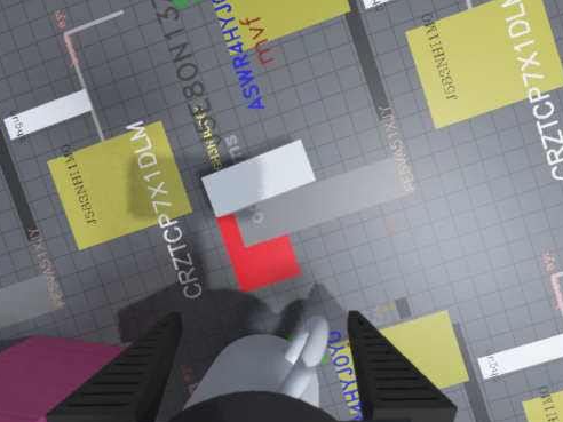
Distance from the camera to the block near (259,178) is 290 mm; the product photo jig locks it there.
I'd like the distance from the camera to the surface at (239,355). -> about 290 mm
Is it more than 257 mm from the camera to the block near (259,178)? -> yes
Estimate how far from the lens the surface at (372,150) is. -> about 311 mm
